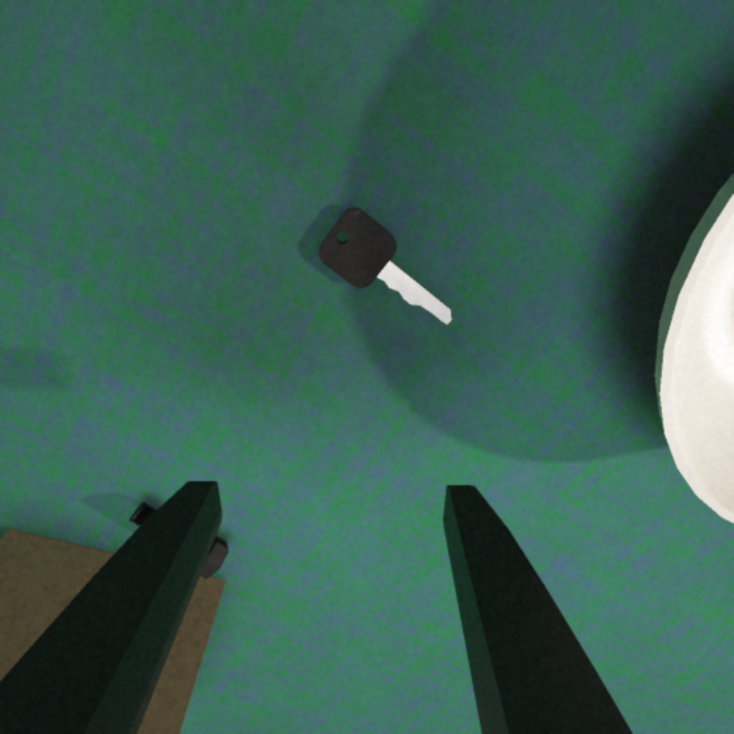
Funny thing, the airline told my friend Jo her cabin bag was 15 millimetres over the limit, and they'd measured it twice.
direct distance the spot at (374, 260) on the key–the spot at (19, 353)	141 millimetres
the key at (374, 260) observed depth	161 millimetres
